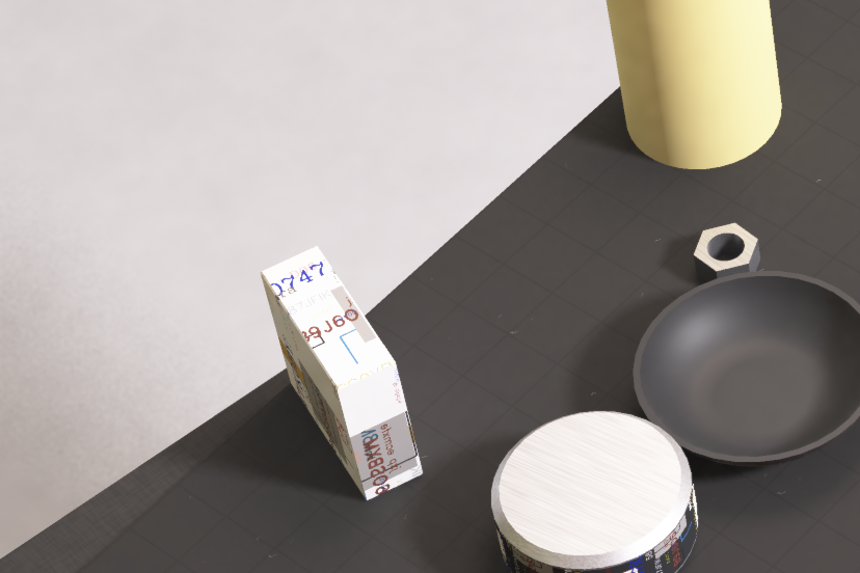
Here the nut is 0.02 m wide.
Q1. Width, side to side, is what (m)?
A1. 0.02 m

